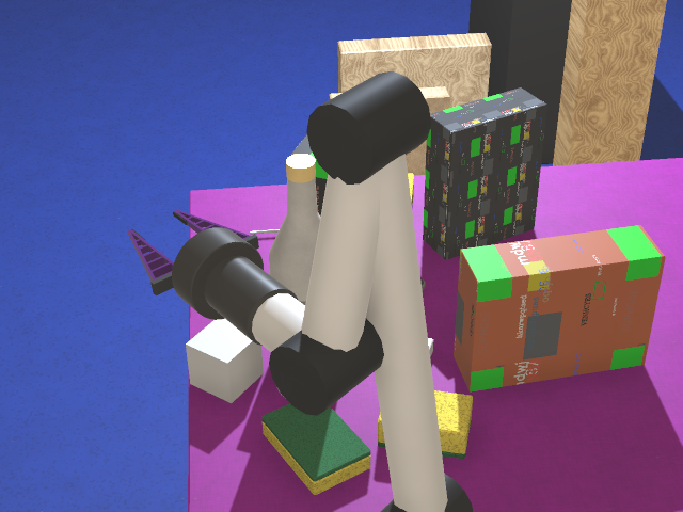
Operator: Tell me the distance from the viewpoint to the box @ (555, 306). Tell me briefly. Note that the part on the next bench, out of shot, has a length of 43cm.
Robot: Depth: 122.9cm.
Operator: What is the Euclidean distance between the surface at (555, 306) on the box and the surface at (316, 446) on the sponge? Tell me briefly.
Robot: Just about 30.7cm.
